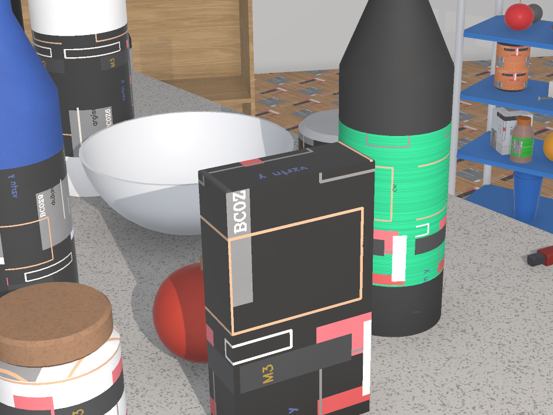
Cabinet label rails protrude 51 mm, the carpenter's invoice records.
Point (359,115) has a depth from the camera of 659 mm.
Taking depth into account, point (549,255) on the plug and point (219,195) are 368 mm apart.
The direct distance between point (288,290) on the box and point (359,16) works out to 3517 mm.
